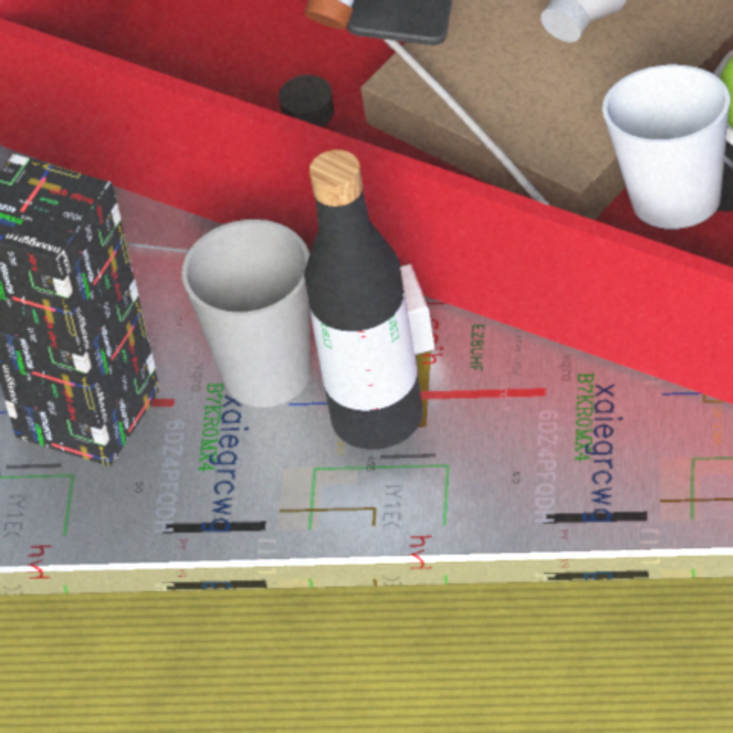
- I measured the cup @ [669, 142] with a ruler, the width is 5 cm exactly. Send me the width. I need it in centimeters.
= 5
